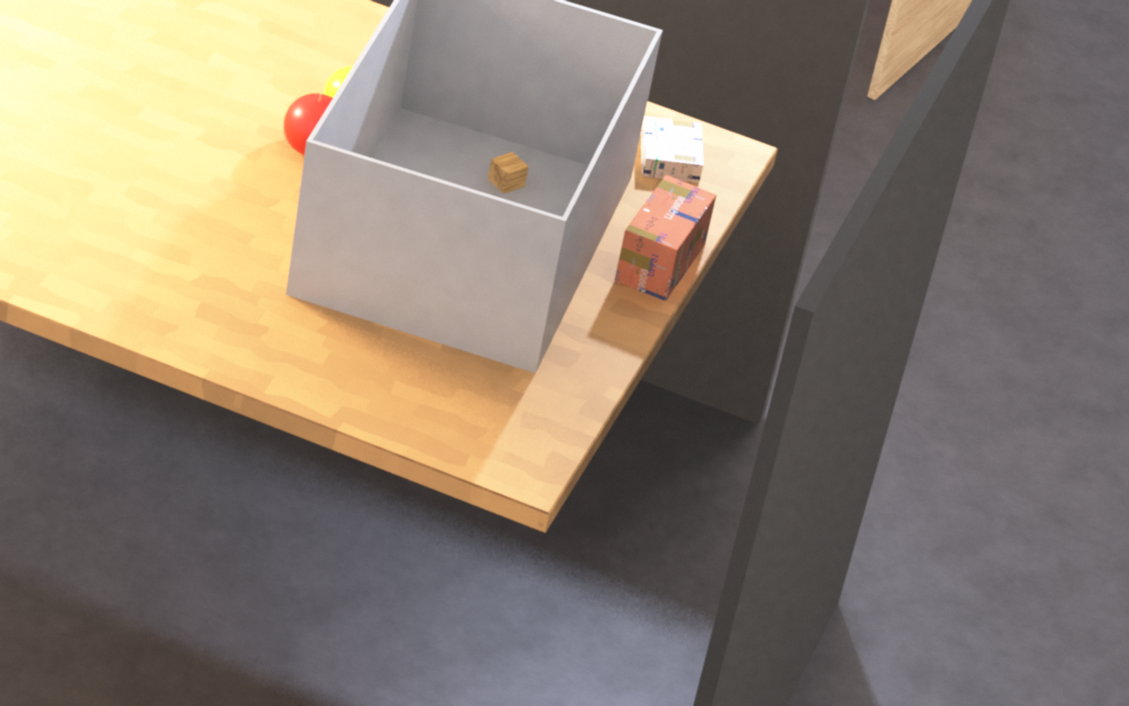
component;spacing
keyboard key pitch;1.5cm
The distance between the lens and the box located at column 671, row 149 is 434cm.
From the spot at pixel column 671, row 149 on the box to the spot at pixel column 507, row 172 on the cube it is 22cm.
